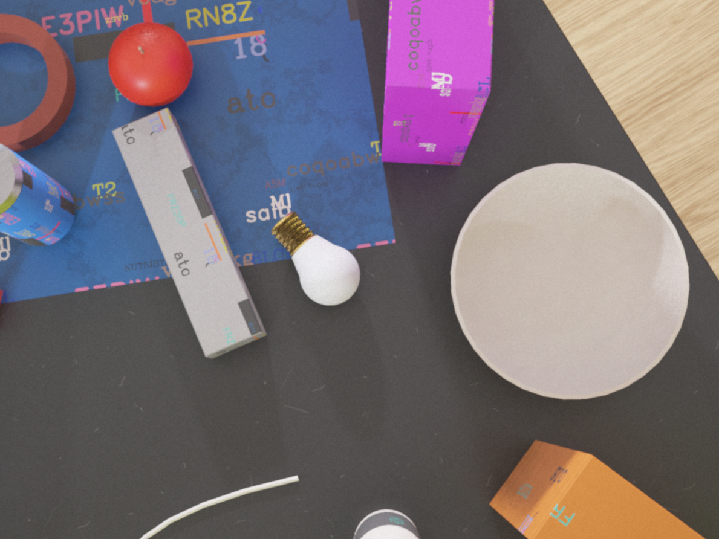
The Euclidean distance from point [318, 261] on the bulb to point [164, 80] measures 0.179 m.
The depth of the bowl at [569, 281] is 0.807 m.
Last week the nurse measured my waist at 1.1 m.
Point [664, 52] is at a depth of 1.795 m.
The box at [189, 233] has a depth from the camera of 0.781 m.
